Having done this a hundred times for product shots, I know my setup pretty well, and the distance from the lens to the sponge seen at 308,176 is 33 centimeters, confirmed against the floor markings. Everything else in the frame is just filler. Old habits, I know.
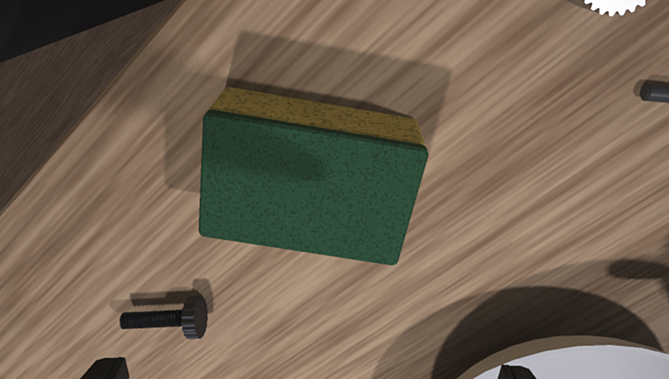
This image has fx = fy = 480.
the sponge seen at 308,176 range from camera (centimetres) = 33
